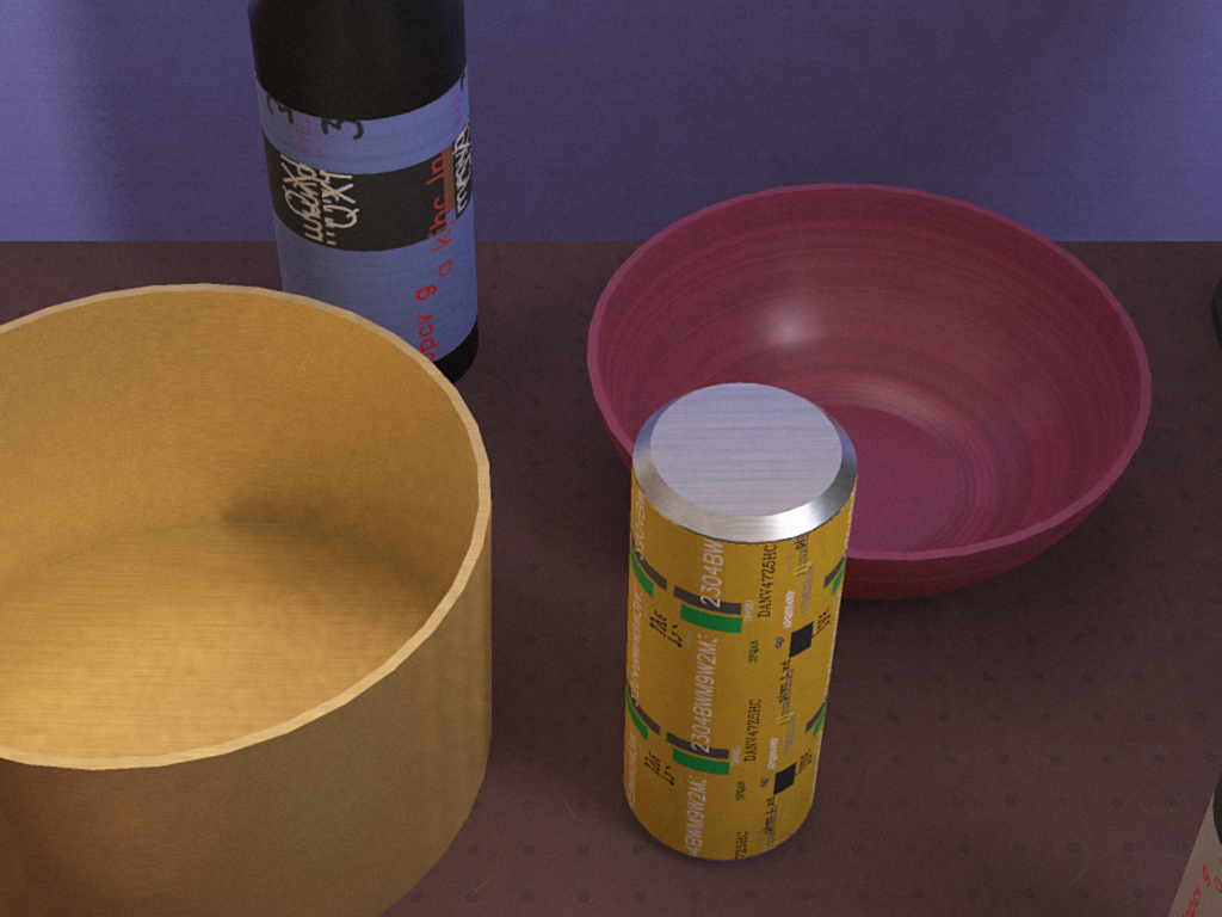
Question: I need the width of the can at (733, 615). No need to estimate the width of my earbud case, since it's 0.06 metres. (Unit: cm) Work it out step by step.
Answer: Depth ≈ 50.8 cm
Edges: (628, 619), (835, 624)
Apparent size = √((835 − 628)² + (624 − 619)²) = 207 px
Focal length ≈ 2060 px
Physical size = depth × apparent size ÷ focal length = 50.8 × 207 ÷ 2060 = 5.1 cm
